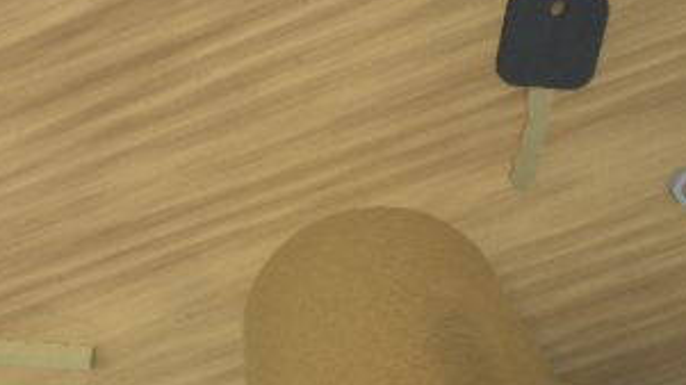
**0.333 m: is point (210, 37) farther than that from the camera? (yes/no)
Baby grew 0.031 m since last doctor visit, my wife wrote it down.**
no

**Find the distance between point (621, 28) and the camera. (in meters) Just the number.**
0.249

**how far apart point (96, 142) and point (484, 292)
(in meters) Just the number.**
0.105

